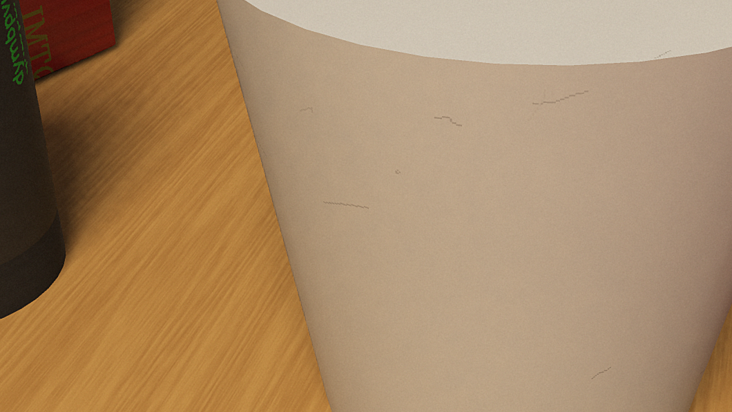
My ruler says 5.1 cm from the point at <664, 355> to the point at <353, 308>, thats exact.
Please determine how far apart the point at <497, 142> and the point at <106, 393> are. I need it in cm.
11.7
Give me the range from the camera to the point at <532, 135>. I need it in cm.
15.6
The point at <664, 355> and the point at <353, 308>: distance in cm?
5.1
